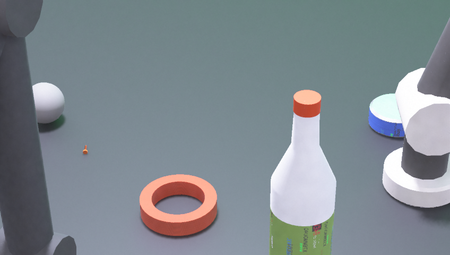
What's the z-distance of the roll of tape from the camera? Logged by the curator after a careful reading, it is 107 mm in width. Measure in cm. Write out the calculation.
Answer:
Real size ≈ 10.7 cm (your figure)
Edge pixels: (140, 205), (216, 205)
Size in the image = 216 − 140 = 76 px
Focal length ≈ 930 px
Distance = focal length × real size ÷ size in the image = 930 × 10.7 ÷ 76 = 130.9 cm
